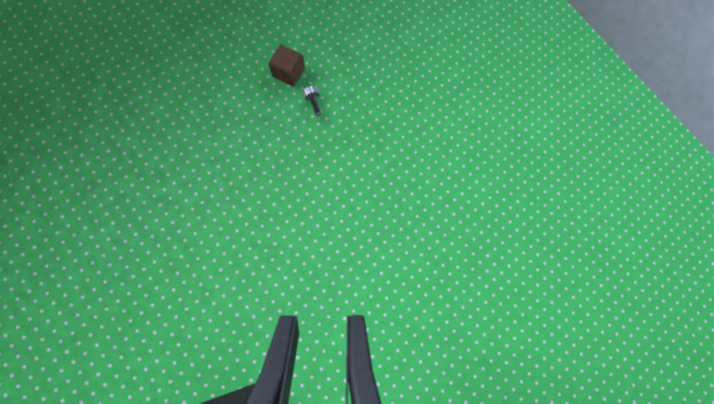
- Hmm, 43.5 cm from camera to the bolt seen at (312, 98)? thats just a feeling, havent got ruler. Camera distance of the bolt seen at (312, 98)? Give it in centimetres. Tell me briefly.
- 26.3 centimeters, roughly.
